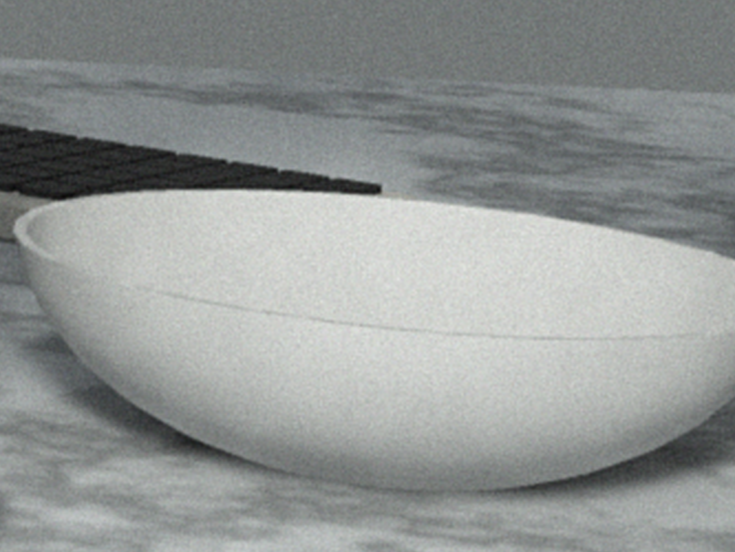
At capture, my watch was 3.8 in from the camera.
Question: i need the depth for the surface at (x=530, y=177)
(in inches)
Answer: 54.8 in

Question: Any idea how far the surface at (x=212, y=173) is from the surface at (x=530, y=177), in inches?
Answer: 8.2 in

